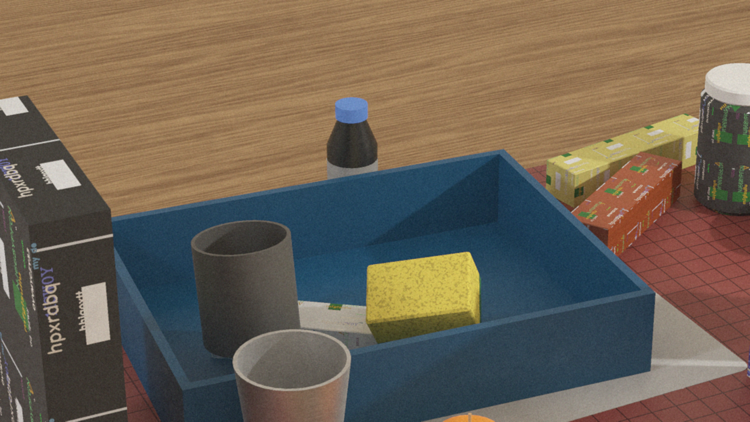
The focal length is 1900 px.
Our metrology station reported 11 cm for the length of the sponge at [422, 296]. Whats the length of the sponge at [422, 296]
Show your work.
Physical span ≈ 11.0 cm (your figure)
There's nothing to calculate: the length is 11.0 cm.
